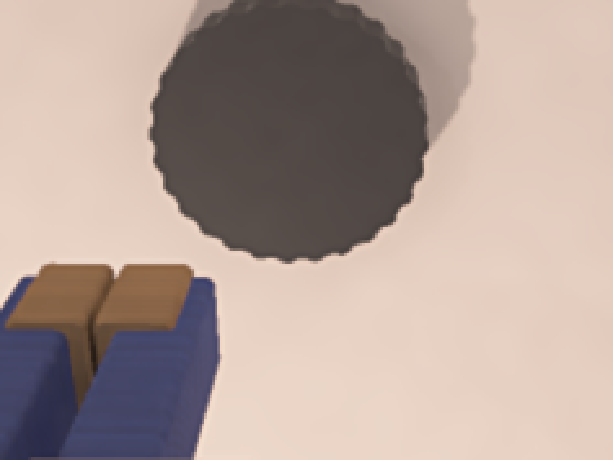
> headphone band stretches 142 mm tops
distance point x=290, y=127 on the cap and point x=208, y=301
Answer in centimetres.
6.6cm
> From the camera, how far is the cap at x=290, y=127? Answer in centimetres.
19.5cm
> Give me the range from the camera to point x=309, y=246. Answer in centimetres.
20.6cm
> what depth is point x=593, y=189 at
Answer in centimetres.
20.9cm
